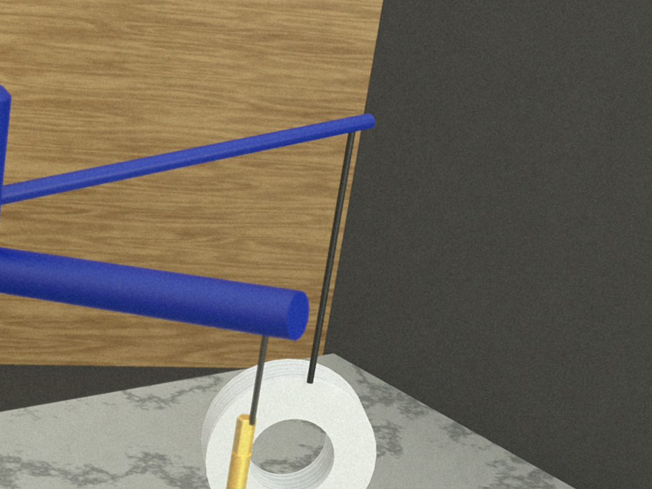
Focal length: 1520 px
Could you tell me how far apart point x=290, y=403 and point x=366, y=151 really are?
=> about 643 mm
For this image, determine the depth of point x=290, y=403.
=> about 555 mm
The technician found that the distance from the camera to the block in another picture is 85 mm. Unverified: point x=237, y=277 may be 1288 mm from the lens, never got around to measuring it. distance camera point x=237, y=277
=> about 2798 mm
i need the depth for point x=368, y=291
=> about 1195 mm
